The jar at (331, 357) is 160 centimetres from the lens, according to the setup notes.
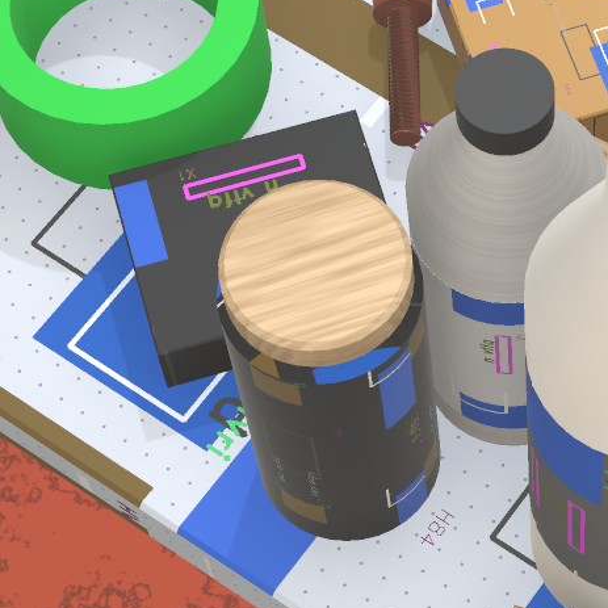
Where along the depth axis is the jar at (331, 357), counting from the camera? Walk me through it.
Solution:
Depth ≈ 160.0 cm (from the question)
No estimate is needed, so the answer is 160.0 cm.
